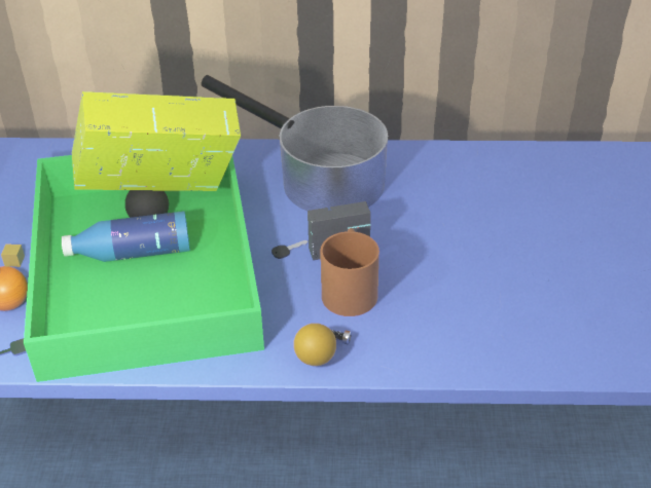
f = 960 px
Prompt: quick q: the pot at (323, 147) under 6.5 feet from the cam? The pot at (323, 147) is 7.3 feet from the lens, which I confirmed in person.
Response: no

